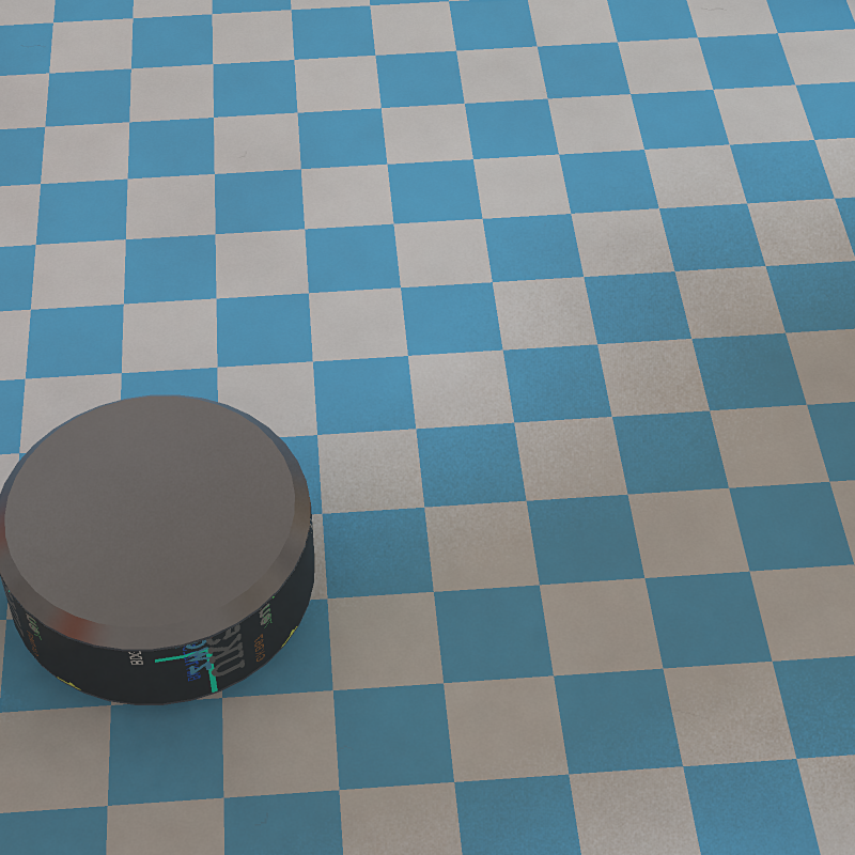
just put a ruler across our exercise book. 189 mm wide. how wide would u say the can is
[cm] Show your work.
Distance from the camera ≈ 47.0 cm
Endpoints: (5, 591), (310, 508)
Size in the image = √((310 − 5)² + (591 − 508)²) = 316 px
Focal length ≈ 1790 px
Real size = distance from the camera × size in the image ÷ focal length = 47.0 × 316 ÷ 1790 = 8.3 cm
